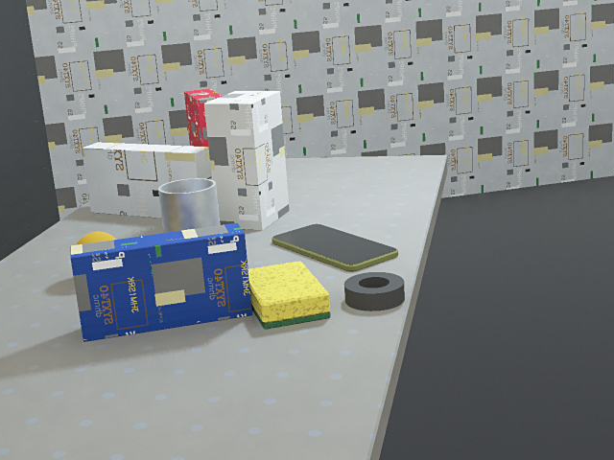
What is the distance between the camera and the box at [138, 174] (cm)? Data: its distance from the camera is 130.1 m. That 130.1 m doesn't fit this picture. I'd estimate 130.1 cm.
